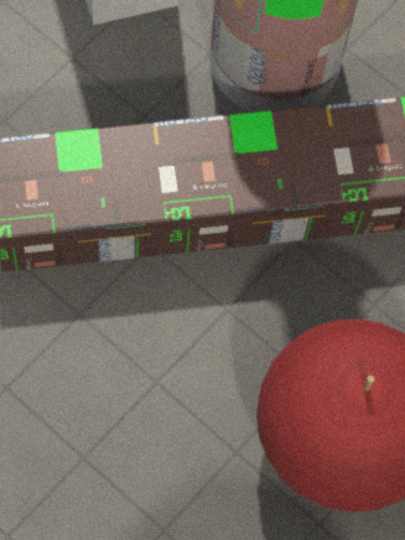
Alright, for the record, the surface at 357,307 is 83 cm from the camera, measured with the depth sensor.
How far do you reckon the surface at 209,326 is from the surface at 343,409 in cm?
13.3 cm
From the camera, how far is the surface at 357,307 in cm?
83 cm
